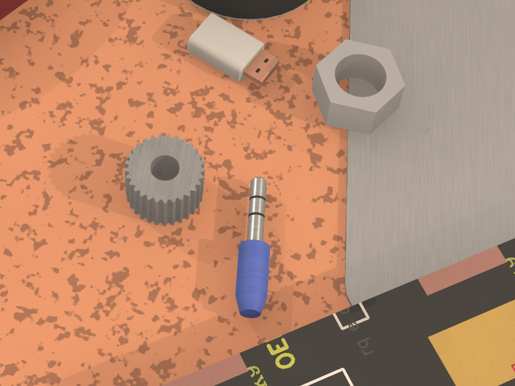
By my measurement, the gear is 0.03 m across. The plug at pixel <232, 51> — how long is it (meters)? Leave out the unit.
0.037
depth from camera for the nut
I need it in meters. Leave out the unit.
0.54
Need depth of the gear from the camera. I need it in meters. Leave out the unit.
0.512
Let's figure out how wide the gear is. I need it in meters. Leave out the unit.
0.03
